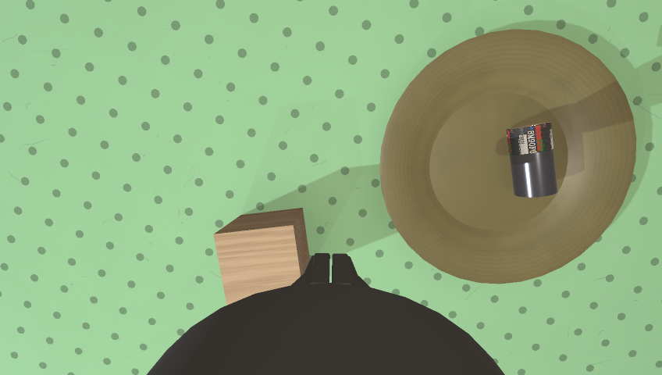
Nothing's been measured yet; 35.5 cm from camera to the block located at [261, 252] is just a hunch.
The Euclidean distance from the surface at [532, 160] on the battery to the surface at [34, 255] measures 40.1 cm.
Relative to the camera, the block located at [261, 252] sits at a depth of 17.5 cm.
